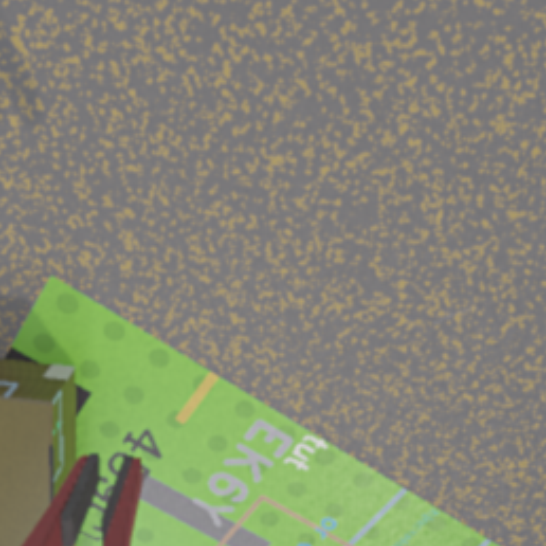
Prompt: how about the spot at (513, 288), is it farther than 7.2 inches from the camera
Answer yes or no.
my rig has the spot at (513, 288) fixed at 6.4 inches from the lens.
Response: no

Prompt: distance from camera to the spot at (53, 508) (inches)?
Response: approx. 3.6 inches

